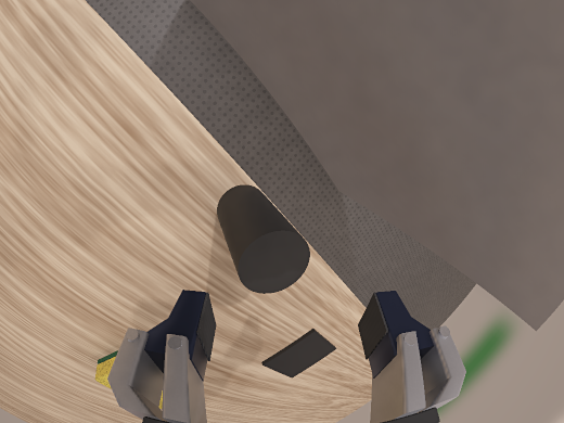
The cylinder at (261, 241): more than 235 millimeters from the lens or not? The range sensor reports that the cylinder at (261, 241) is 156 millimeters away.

Nope

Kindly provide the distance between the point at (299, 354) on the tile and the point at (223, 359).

133 millimeters

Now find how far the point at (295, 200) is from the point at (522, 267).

1463 millimeters

